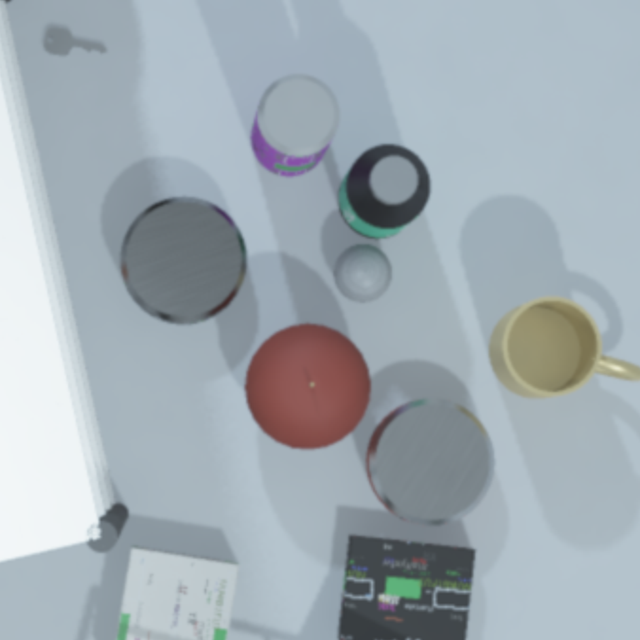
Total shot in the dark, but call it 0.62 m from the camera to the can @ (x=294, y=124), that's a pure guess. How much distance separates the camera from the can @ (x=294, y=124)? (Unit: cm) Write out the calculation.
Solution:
Real size: about 5.2 cm
Endpoints: (258, 107), (331, 143)
Size in pixels = sqrt((331 - 258)^2 + (143 - 107)^2) = 81 px
Focal length: about 2680 px
Depth = focal length * real size / size in pixels = 2680 * 5.2 / 81 = 172.0 cm
